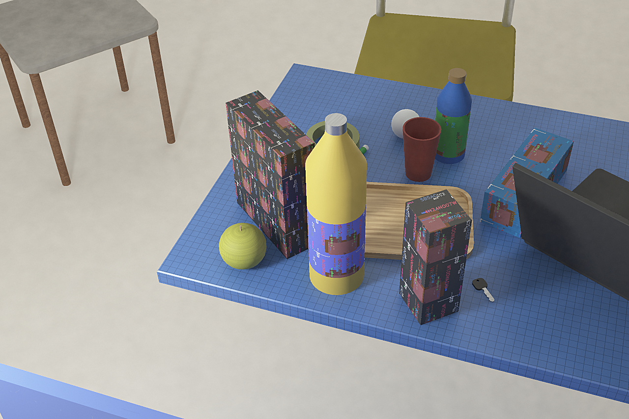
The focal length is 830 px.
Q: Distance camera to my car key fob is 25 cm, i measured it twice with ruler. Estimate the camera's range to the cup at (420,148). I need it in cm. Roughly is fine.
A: 145
